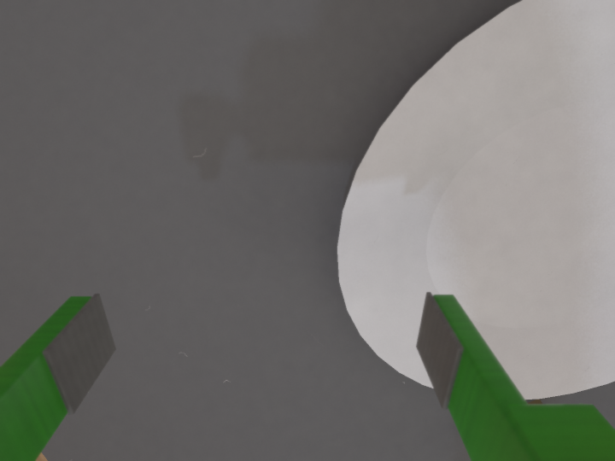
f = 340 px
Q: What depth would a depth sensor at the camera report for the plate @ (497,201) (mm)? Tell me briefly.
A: Maybe 185 millimetres.
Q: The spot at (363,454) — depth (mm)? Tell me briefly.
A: Roughly 300 millimetres from the viewpoint.
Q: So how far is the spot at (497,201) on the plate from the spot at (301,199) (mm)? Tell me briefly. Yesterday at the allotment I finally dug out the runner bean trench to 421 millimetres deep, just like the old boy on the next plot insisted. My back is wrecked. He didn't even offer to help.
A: Roughly 105 millimetres.
